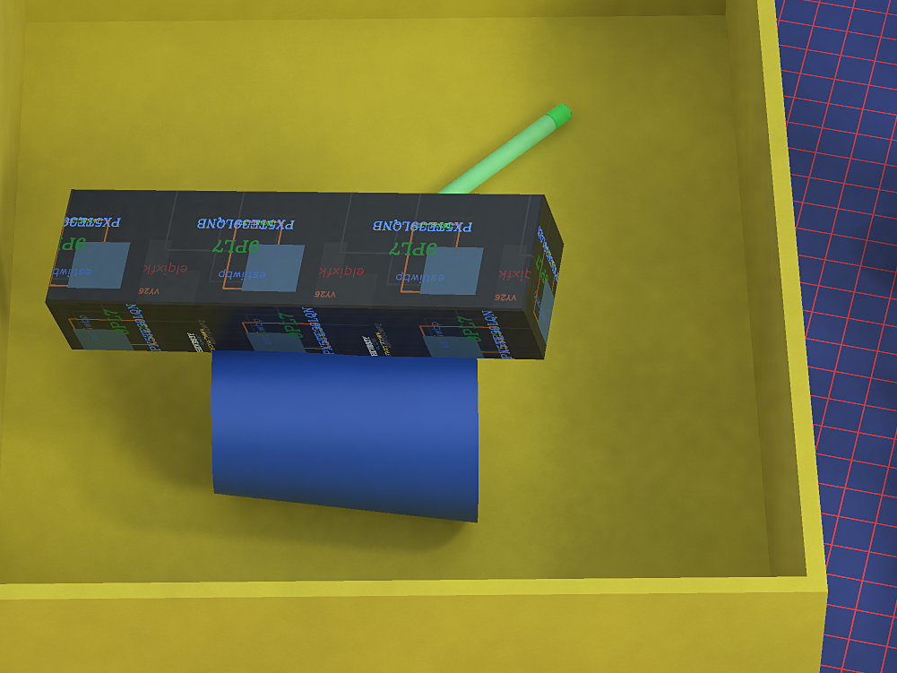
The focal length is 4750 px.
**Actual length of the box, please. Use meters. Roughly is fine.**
0.2

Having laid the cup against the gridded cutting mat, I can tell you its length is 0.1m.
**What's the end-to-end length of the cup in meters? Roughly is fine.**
0.1

